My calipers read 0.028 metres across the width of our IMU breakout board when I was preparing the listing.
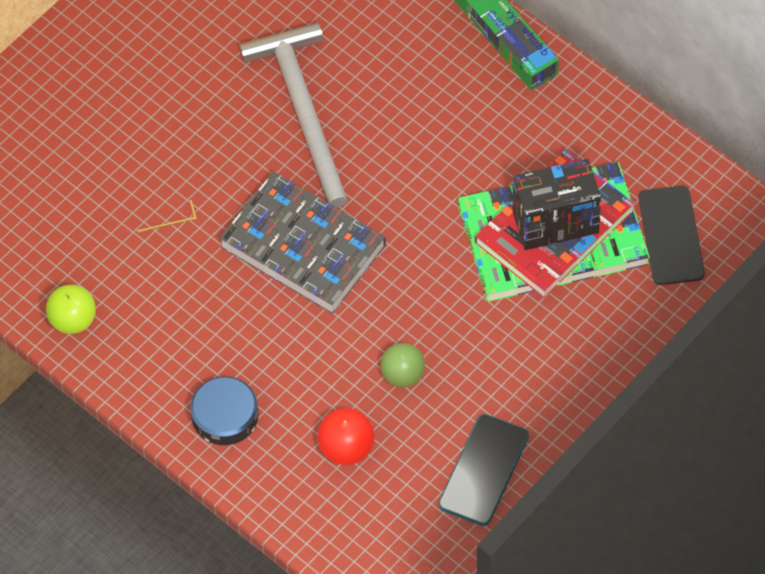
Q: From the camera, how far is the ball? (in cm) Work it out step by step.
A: Actual size ≈ 5.4 cm
Endpoints: (381, 365), (424, 365)
Size in the image = 424 - 381 = 43 px
Focal length ≈ 3630 px
Depth = focal length × actual size / size in the image = 3630 × 5.4 / 43 = 455.9 cm
